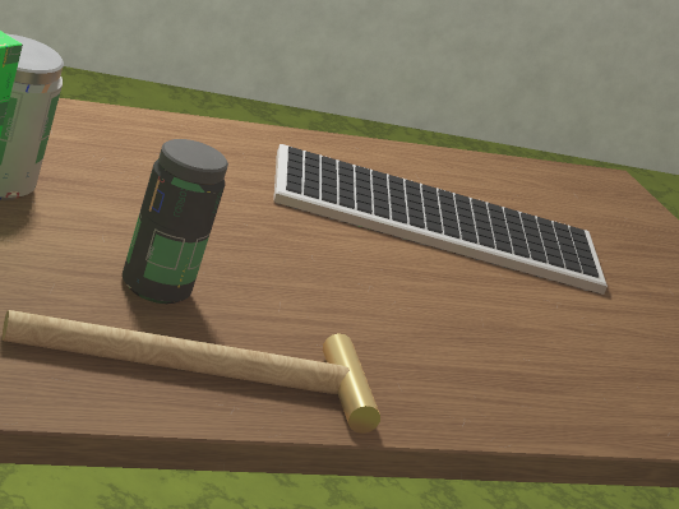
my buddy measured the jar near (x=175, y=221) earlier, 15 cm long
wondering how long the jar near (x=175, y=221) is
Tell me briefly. It's 15 cm.
